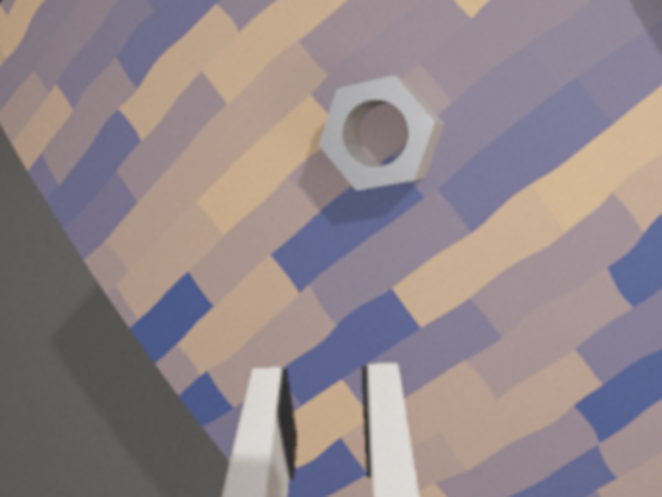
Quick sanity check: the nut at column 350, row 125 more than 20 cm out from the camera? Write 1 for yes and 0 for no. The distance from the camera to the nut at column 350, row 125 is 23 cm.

1.

